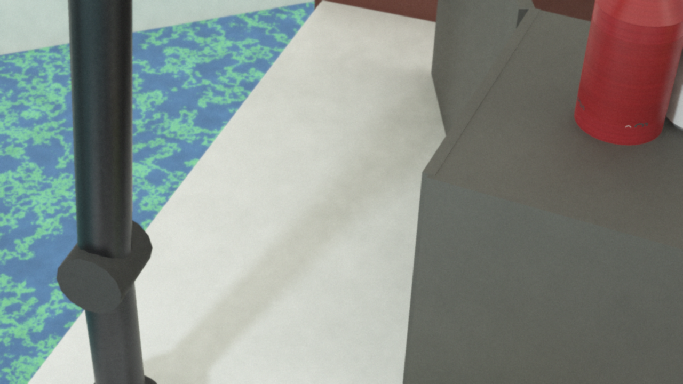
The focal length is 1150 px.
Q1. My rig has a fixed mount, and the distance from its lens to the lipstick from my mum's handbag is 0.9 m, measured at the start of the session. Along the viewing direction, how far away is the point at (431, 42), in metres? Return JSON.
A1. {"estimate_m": 1.519}

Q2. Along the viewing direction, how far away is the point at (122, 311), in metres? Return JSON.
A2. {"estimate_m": 0.882}

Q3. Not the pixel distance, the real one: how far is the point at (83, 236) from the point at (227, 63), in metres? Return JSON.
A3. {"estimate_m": 2.171}

